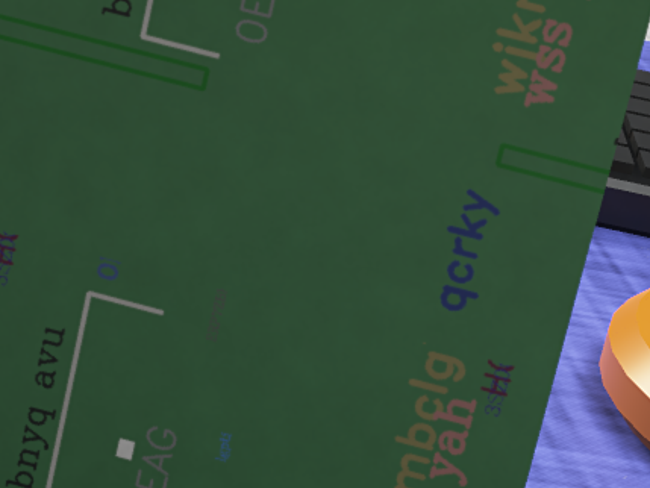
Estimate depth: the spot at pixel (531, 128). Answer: About 26.5cm.
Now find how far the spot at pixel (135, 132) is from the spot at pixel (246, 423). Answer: Close to 3.3cm.
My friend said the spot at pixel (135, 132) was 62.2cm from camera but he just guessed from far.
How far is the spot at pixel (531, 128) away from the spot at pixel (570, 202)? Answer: My estimate is 0.9cm.
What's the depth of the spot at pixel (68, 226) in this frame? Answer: Approximately 27.6cm.
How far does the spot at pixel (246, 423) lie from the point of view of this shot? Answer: Looks like 27.9cm.
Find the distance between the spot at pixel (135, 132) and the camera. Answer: The spot at pixel (135, 132) sits about 27.2cm away.
